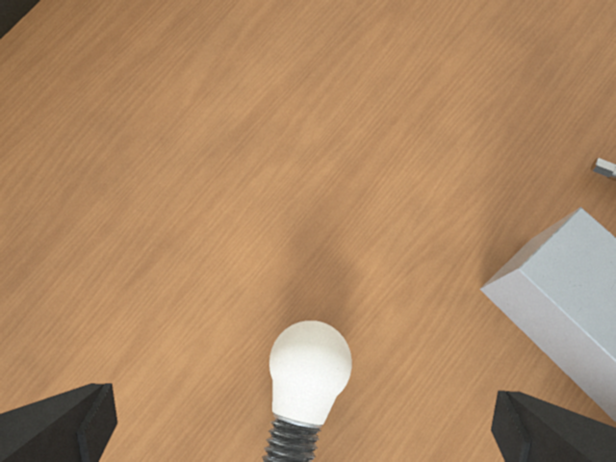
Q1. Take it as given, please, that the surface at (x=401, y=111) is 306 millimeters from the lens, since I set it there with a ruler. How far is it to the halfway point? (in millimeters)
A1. 153

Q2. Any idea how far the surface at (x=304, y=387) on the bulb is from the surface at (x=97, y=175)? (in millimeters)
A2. 176

